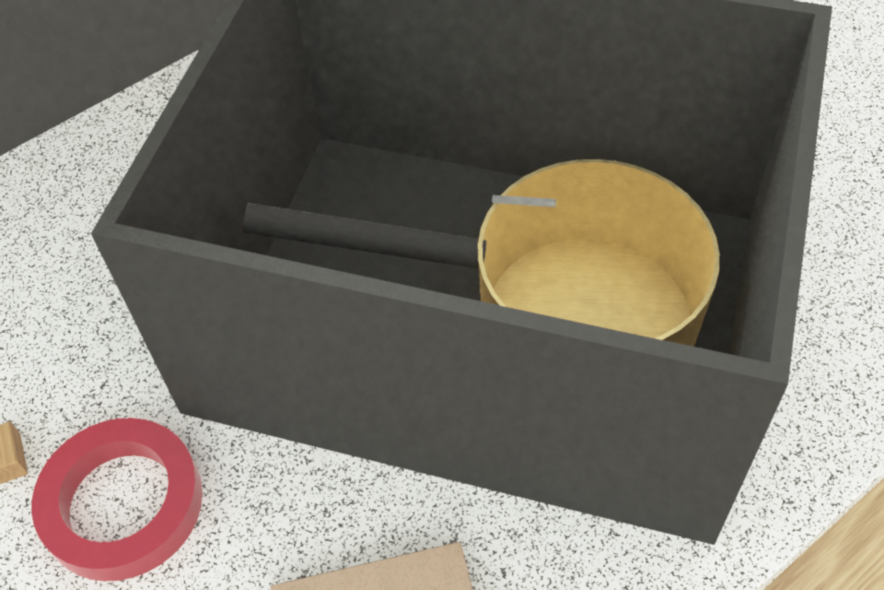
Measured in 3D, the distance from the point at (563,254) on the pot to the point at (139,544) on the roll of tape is 39.2 centimetres.
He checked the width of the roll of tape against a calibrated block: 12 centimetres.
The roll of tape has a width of 12 centimetres.
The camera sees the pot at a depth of 91.8 centimetres.
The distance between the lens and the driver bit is 81.7 centimetres.
